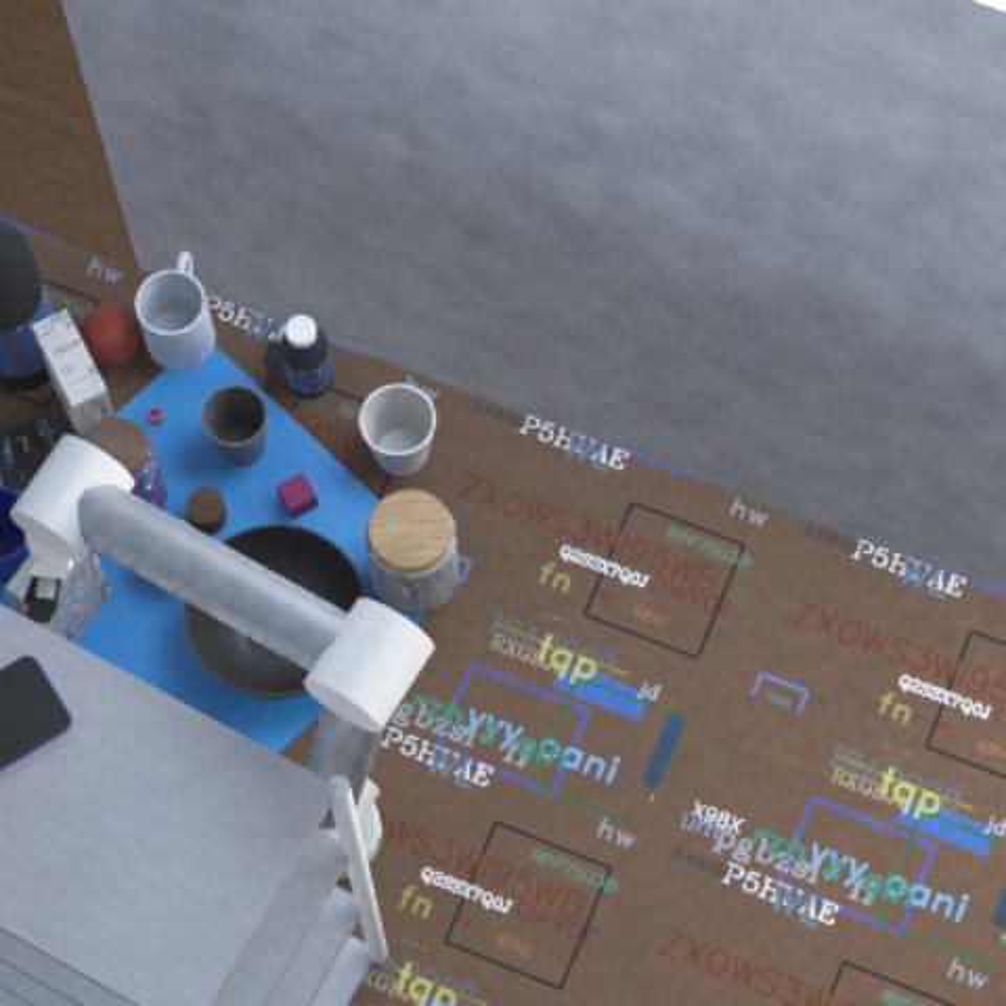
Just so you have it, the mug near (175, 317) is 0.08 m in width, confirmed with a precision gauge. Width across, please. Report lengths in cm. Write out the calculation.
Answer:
Actual span = 8.0 cm (your figure)
Answer: 8.0 cm
